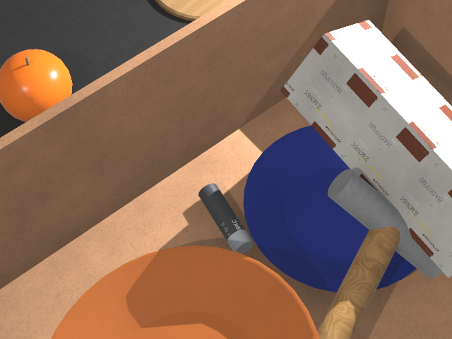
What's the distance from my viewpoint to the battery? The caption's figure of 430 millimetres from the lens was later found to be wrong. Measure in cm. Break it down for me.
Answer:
Physical span ≈ 6.7 cm
Endpoints: (205, 187), (246, 251)
Span in pixels = sqrt((246 - 205)^2 + (251 - 187)^2) = 76 px
Focal length ≈ 880 px
Distance = focal length * physical span / span in pixels = 880 * 6.7 / 76 = 77.6 cm
